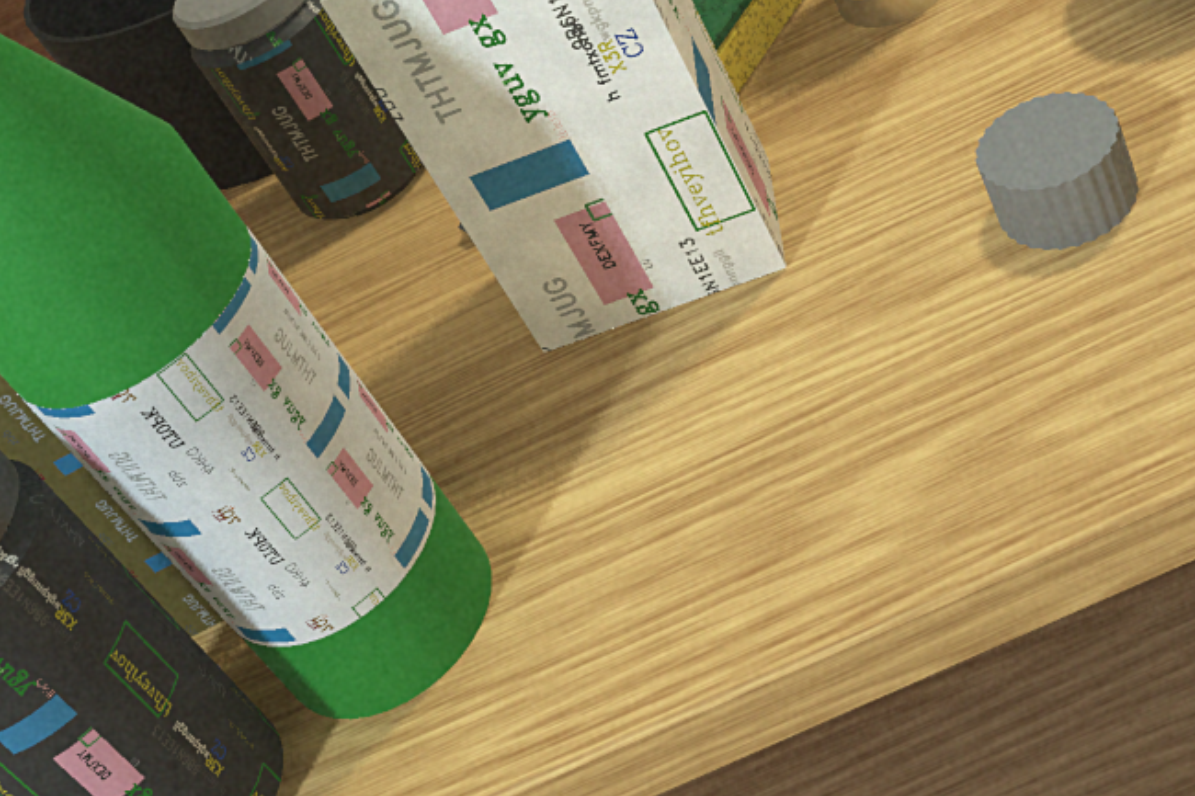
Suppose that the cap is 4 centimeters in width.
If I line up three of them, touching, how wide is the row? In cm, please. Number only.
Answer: 12
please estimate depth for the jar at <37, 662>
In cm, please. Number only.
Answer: 40.4
